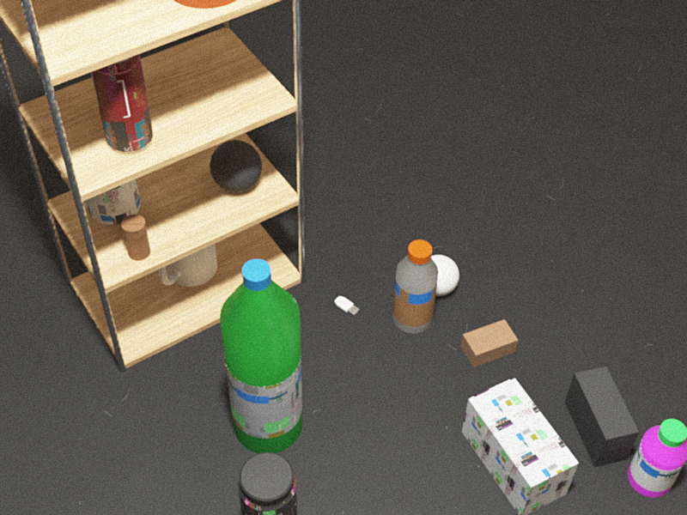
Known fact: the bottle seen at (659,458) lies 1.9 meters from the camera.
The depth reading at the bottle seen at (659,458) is 1.9 meters.
